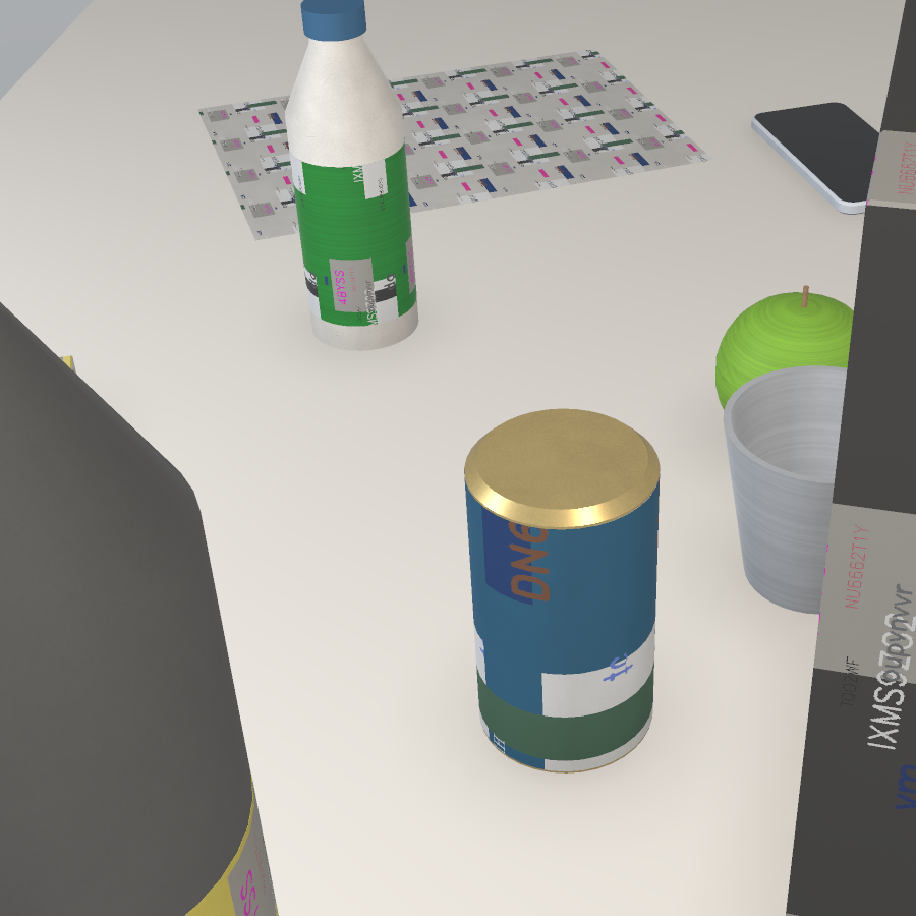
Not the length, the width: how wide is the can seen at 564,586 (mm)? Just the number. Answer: 63
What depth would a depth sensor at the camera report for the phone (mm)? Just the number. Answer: 974
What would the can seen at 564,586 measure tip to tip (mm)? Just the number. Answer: 132
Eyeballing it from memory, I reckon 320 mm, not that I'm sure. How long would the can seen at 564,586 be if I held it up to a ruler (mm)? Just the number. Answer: 132
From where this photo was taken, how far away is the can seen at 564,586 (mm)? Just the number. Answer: 504
